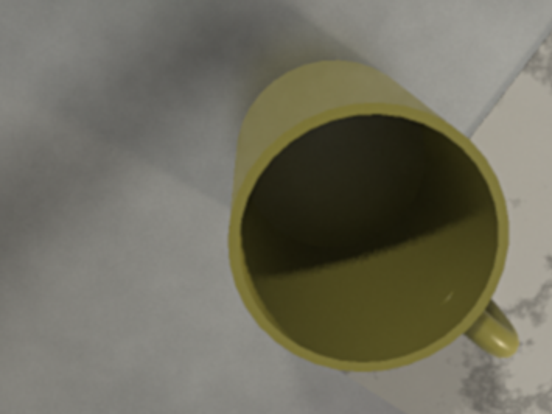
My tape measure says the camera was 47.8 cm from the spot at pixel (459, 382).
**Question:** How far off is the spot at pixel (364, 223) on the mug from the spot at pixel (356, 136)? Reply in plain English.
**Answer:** Taking depth into account, the spot at pixel (364, 223) on the mug and the spot at pixel (356, 136) are 4.8 cm apart.

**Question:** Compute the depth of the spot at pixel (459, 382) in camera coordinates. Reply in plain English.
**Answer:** The depth of the spot at pixel (459, 382) is 47.8 cm.

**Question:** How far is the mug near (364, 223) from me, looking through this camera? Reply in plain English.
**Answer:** The mug near (364, 223) sits 44.4 cm from the camera.

